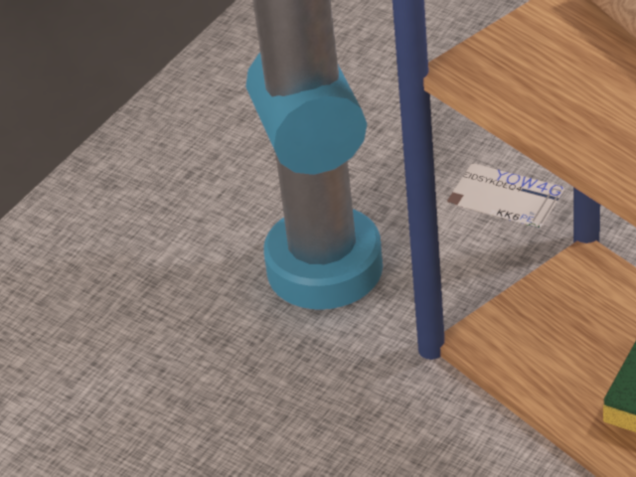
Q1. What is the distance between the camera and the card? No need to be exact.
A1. 160 centimeters

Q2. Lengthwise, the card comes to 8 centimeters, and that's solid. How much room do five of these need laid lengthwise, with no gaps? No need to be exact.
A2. 40 centimeters

